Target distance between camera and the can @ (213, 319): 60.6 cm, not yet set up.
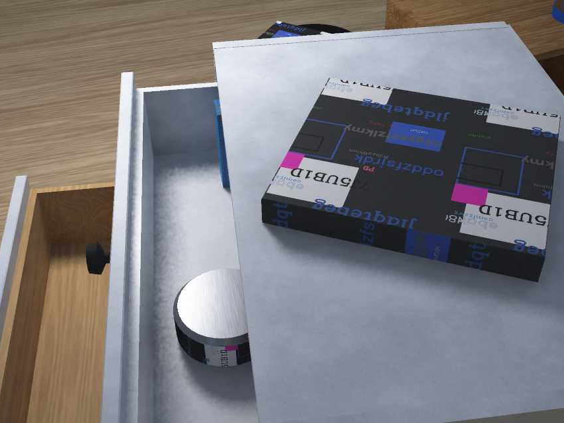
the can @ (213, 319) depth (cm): 60.9
